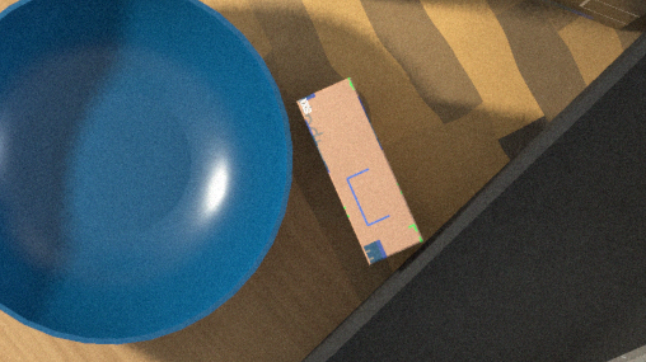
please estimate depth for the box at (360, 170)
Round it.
~107 centimeters
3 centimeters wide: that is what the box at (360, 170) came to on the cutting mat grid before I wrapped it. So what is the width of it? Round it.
3 centimeters
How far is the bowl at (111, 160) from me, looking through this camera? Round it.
~115 centimeters
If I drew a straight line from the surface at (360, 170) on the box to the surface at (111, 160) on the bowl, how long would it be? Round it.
~16 centimeters
